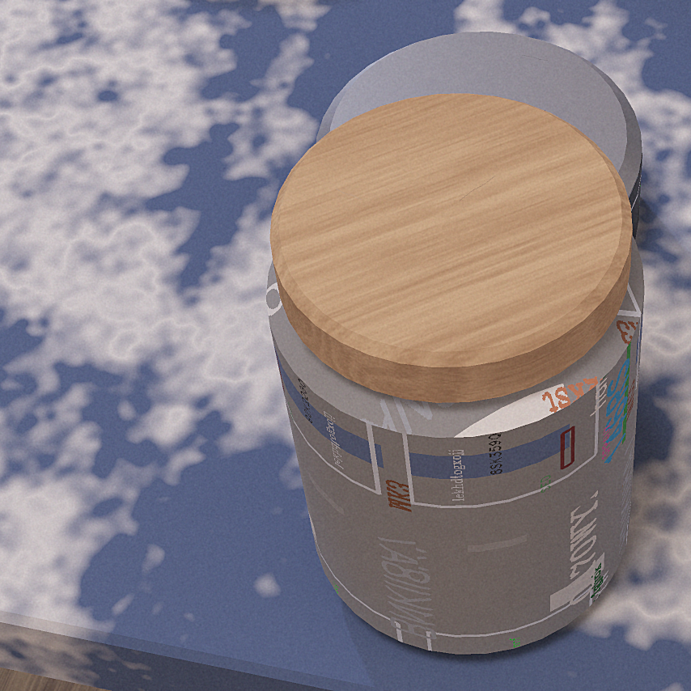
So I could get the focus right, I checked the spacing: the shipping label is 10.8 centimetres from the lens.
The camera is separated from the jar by 31.9 centimetres.
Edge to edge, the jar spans 7.2 centimetres.
